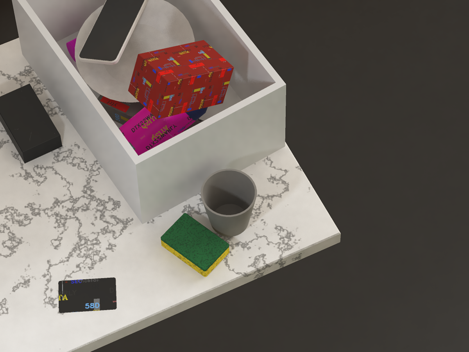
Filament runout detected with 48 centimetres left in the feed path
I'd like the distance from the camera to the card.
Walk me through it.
Real size ≈ 8.5 cm
Edge pixels: (58, 297), (116, 293)
Apparent size = √((116 - 58)² + (297 - 293)²) = 58 px
Focal length ≈ 1810 px
Distance = focal length · real size / apparent size = 1810 · 8.5 / 58 = 265.3 cm
